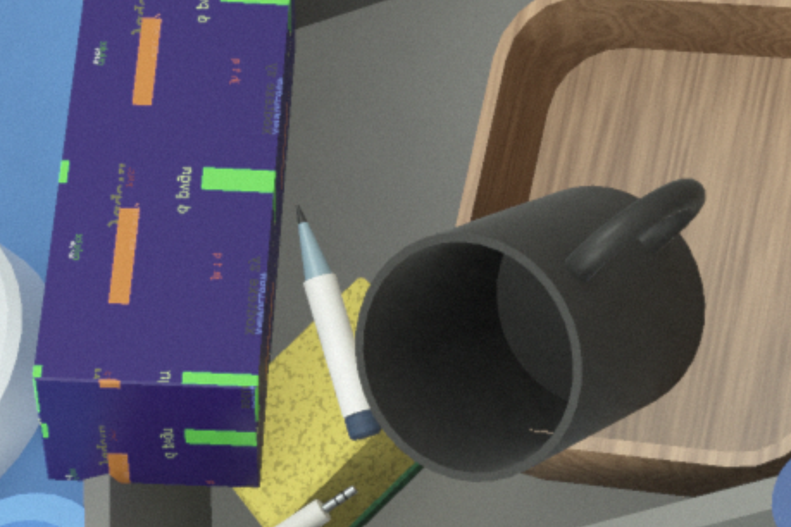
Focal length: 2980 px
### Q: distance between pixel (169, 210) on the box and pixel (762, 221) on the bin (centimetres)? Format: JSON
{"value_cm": 21}

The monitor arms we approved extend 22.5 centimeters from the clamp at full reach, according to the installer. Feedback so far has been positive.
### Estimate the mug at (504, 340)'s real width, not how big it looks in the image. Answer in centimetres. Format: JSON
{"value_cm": 7.8}

